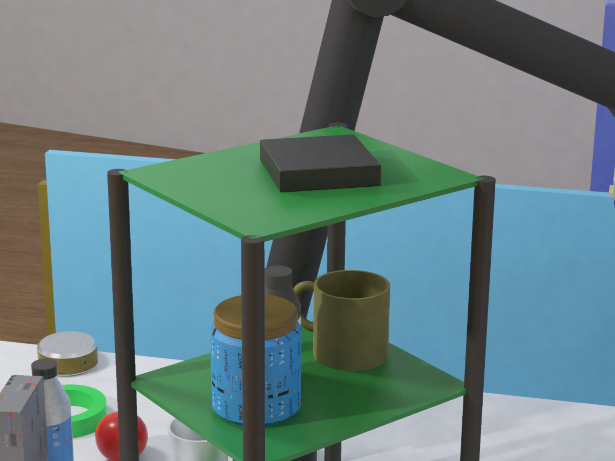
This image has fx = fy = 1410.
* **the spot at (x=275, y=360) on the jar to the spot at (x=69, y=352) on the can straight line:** 0.7 m
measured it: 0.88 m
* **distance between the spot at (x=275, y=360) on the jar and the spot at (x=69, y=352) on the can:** 0.88 m
